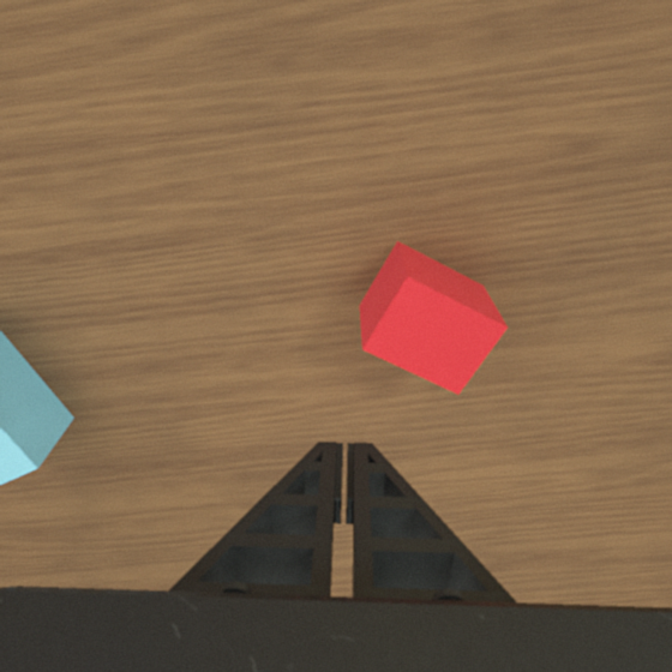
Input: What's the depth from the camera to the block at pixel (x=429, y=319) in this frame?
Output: ~21.7 centimetres.
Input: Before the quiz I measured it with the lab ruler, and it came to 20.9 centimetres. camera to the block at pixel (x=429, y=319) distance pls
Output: 20.9 centimetres.
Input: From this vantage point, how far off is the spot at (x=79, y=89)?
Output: ~21.4 centimetres.
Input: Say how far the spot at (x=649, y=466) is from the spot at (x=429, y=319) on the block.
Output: ~16.3 centimetres.
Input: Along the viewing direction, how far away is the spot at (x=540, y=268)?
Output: ~24.3 centimetres.
